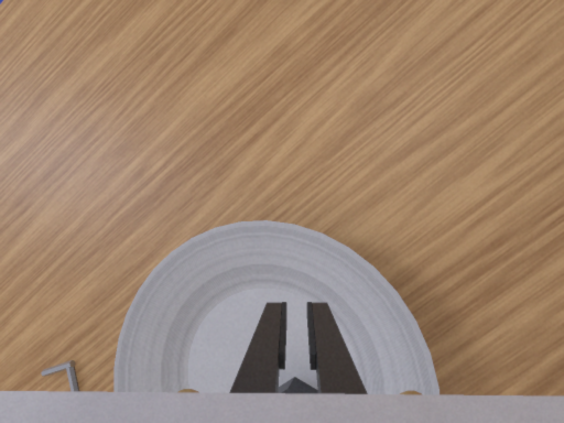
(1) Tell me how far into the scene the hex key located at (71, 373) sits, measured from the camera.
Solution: approximately 23.4 centimetres
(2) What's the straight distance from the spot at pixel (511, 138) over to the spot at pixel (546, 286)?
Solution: approximately 7.9 centimetres
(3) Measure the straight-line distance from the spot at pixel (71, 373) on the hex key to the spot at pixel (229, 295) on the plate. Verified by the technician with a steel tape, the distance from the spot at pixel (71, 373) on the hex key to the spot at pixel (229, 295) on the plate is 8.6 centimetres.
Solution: 8.6 centimetres
